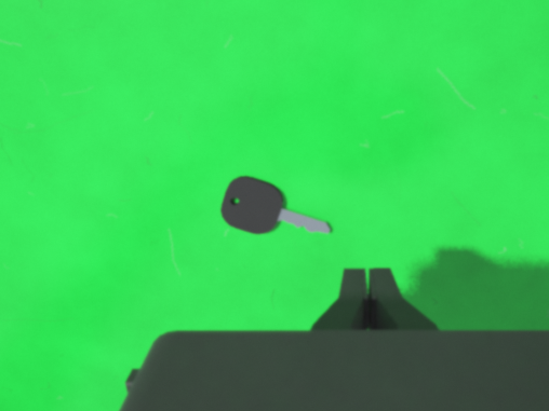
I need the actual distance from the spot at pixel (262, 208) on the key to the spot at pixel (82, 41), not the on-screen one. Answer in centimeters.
Approx. 10.5 cm
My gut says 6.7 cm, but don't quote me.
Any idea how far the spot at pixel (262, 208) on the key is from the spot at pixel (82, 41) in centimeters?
Approx. 10.5 cm
